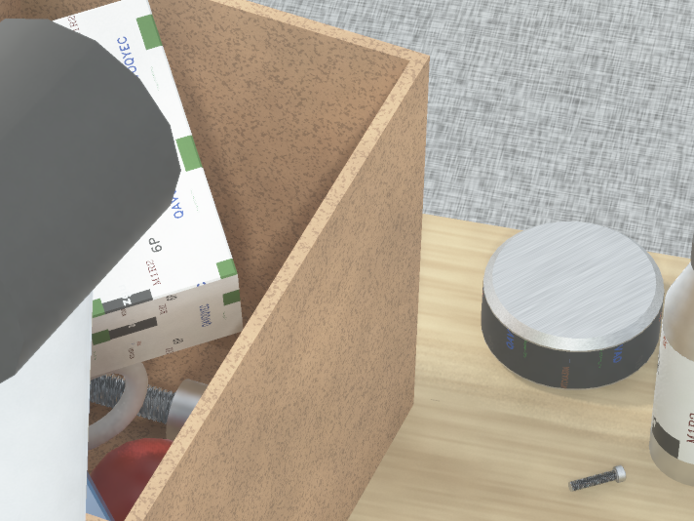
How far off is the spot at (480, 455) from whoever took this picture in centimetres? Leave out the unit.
185
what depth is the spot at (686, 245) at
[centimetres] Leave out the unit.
323.1
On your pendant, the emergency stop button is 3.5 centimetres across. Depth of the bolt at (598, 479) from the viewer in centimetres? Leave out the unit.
183.4
